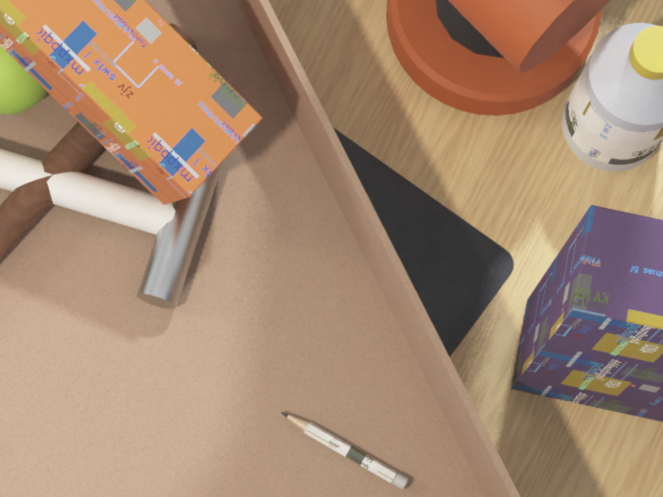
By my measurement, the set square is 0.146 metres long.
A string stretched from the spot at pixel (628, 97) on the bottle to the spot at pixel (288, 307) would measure 0.254 metres.
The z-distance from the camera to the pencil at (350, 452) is 1.235 metres.
